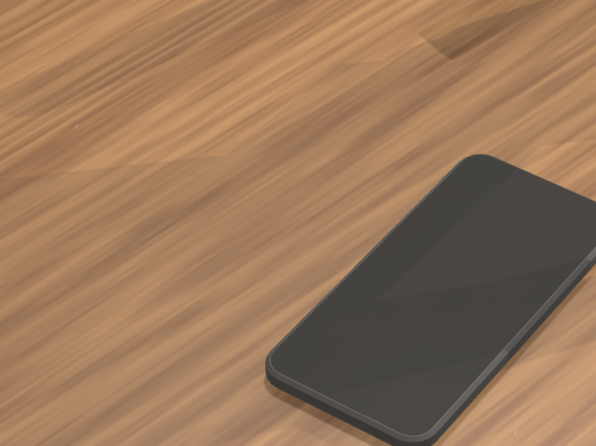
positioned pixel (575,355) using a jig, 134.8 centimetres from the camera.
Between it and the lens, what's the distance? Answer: 134.8 centimetres
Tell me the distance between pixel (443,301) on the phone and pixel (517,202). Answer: approximately 8.9 centimetres
